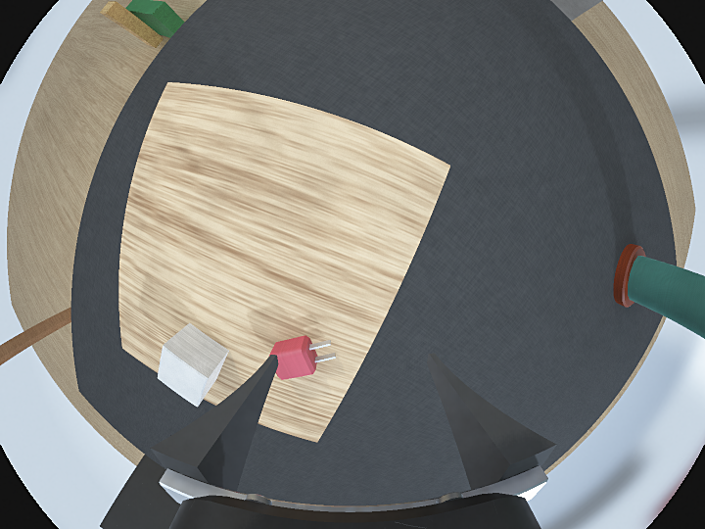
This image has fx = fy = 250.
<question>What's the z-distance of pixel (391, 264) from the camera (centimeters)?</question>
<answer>Looks like 18.5 centimeters.</answer>
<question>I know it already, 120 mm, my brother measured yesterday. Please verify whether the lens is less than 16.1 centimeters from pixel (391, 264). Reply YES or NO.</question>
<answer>YES</answer>
